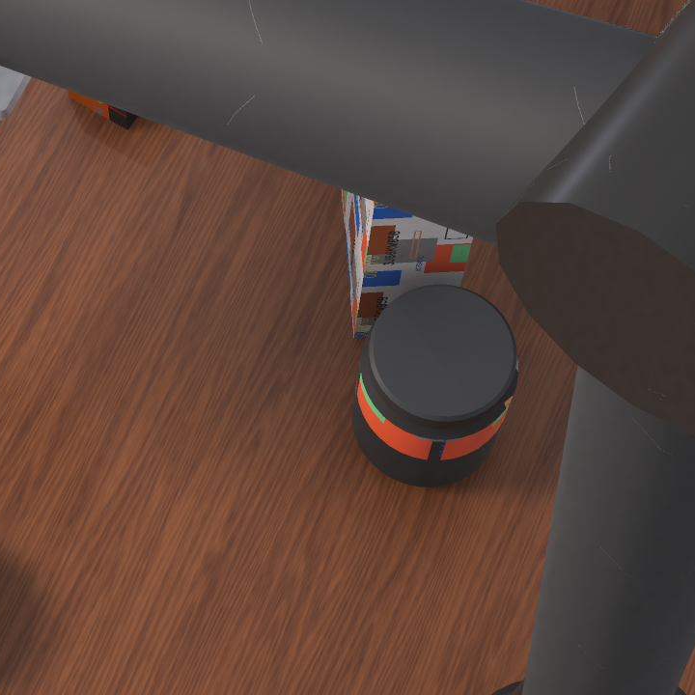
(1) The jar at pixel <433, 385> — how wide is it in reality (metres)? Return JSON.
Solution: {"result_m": 0.077}
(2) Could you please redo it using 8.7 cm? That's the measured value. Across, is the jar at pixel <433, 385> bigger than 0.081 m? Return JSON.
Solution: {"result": true}
